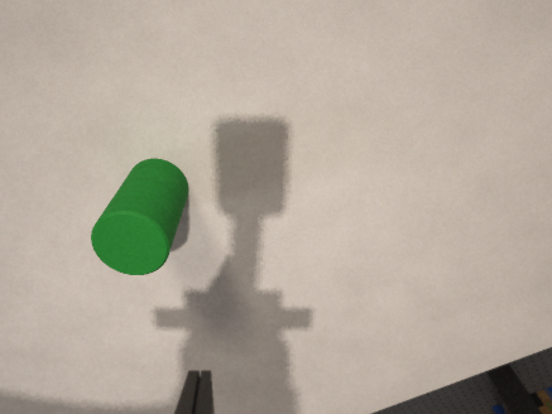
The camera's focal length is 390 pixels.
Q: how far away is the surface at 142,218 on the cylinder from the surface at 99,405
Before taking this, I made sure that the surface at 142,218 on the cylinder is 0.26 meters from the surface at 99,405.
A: I get 0.26 meters.
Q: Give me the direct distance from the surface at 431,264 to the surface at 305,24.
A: It comes to 0.174 meters.
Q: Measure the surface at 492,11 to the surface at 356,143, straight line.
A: It comes to 0.085 meters.
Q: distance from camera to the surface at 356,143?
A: The camera is 0.23 meters from the surface at 356,143.
